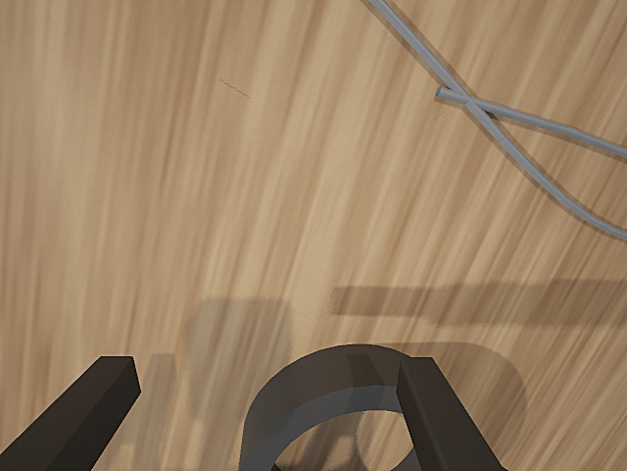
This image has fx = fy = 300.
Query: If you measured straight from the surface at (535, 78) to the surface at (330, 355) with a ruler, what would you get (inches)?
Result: Approx. 5.1 in.
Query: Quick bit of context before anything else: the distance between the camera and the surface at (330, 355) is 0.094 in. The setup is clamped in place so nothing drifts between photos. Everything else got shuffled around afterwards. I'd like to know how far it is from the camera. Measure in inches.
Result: Roughly 4.9 in. The 0.094 in figure must have the wrong number or unit.
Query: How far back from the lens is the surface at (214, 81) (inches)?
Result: Approx. 3.8 in.
